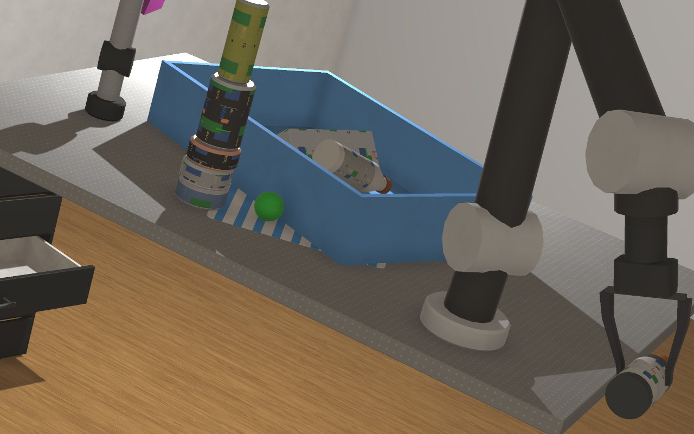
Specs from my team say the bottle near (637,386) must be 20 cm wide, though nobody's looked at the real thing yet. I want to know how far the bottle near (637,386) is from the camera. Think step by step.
True span ≈ 5.5 cm
Edge pixels: (624, 369), (656, 400)
Span in the image = √((656 - 624)² + (400 - 369)²) = 45 px
Focal length ≈ 1540 px
Depth = focal length · true span / span in the image = 1540 · 5.5 / 45 = 188.2 cm
